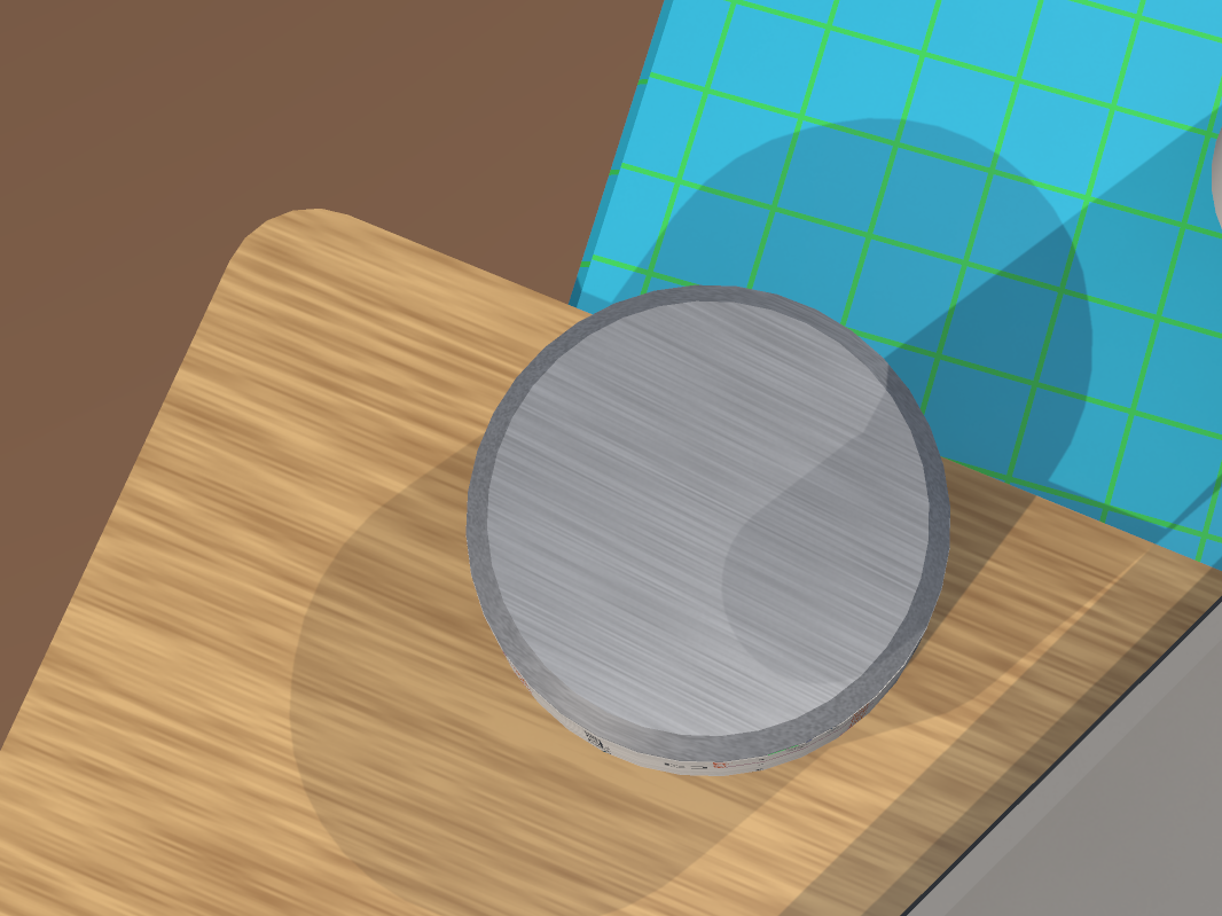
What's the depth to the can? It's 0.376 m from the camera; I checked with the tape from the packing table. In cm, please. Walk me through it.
Distance = 37.6 cm (given)
So the depth is 37.6 cm.
